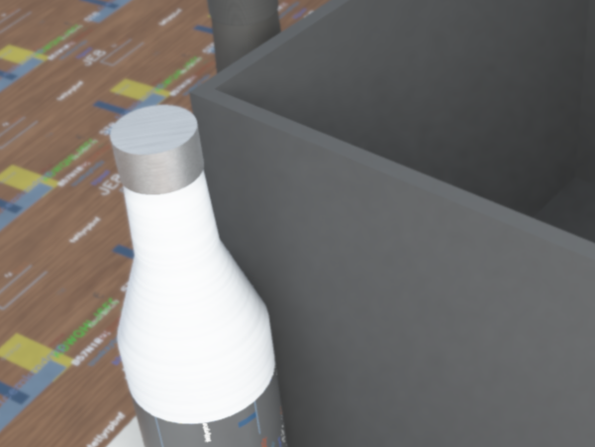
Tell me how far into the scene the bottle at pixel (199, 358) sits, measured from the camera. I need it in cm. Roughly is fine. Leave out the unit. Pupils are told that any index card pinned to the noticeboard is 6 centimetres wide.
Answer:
43
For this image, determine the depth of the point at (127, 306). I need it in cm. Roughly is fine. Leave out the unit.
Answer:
43
